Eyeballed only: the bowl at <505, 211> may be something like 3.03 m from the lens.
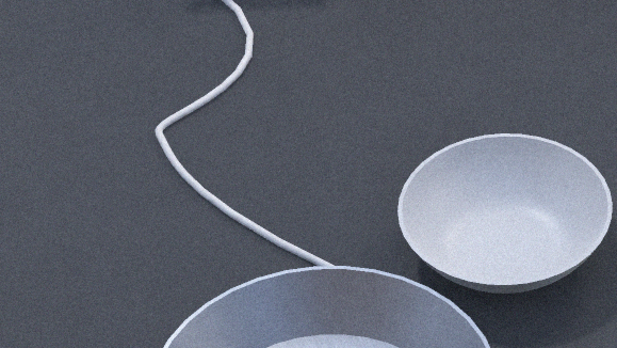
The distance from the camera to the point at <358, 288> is 2.66 m.
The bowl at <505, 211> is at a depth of 2.75 m.
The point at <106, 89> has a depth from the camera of 2.87 m.
